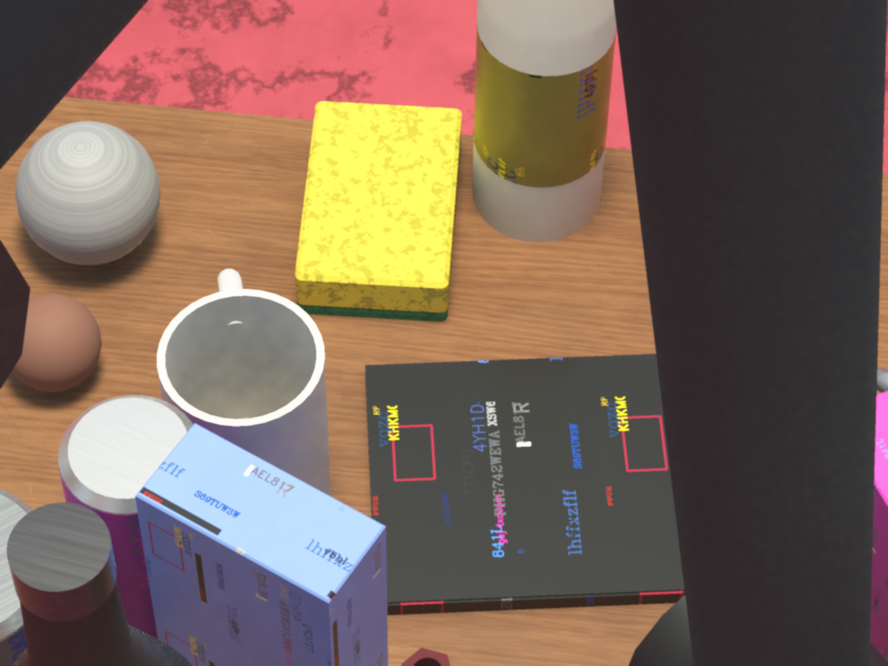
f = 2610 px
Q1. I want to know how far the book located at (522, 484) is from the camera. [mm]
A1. about 1112 mm

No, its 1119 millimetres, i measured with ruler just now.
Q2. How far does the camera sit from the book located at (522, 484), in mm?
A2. 1119 mm

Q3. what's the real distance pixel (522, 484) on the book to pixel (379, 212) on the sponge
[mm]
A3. about 149 mm

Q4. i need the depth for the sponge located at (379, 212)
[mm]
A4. about 1181 mm

